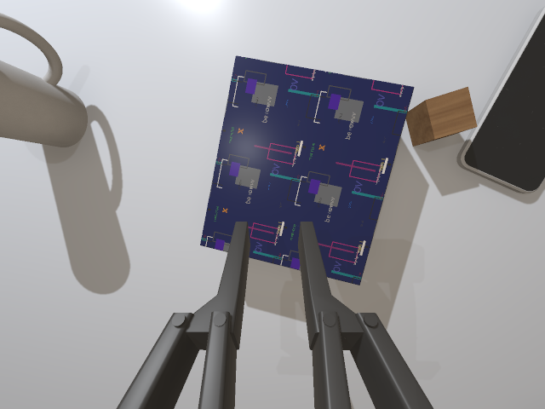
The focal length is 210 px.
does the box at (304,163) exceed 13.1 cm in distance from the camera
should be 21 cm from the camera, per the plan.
Yes
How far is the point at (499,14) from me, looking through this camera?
19.1 cm
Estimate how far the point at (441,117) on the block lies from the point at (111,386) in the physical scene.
45.9 cm
